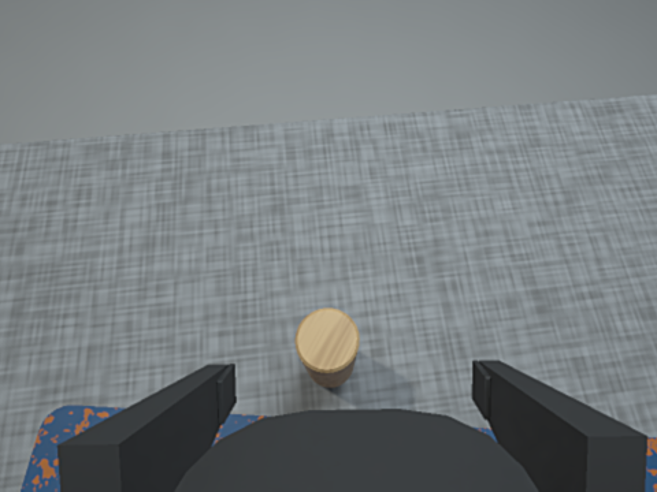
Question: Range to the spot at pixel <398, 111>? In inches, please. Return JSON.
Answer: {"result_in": 52.6}

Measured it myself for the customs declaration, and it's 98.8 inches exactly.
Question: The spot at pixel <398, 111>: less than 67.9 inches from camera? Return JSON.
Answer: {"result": false}

